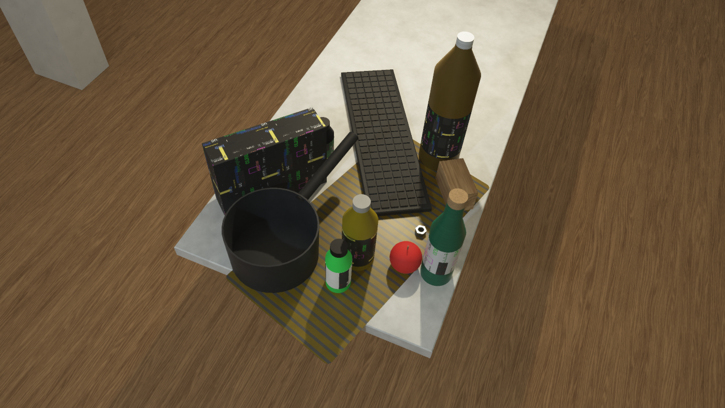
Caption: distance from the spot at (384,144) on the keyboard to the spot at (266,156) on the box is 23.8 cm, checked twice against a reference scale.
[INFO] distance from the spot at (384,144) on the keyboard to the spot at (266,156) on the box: 23.8 cm
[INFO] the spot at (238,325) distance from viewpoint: 137.9 cm
